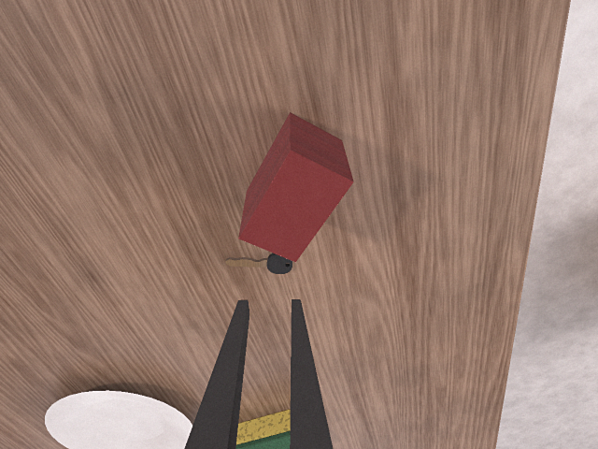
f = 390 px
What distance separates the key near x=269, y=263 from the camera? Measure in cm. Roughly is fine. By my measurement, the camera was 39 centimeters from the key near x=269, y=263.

39

